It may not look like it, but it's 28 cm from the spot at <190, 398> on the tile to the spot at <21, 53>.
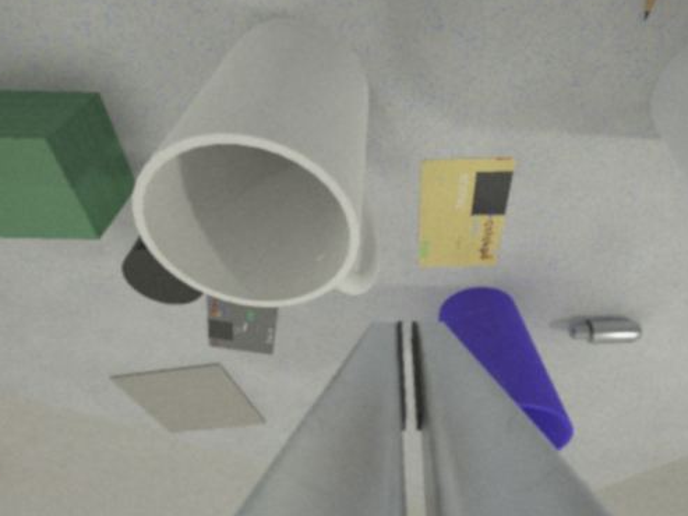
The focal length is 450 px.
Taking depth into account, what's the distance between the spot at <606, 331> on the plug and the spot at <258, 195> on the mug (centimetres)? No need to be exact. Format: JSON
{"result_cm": 24}
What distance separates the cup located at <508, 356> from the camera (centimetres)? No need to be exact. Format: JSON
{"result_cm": 24}
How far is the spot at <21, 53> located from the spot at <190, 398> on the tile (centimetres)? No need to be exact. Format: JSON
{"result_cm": 28}
